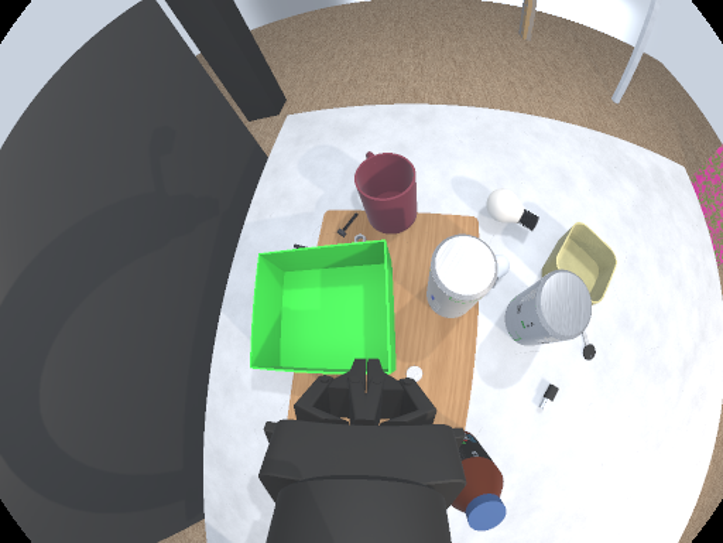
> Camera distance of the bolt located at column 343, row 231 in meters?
Approx. 0.395 m
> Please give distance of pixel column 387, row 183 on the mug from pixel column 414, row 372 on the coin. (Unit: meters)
Approx. 0.276 m
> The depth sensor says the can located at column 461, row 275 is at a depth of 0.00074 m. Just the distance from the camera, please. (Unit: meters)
It looks closer to 0.231 m, so I'd double-check that 0.00074 m.
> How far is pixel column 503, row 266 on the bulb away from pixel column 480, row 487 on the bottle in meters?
Approx. 0.26 m
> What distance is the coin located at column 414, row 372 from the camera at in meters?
Approx. 0.322 m
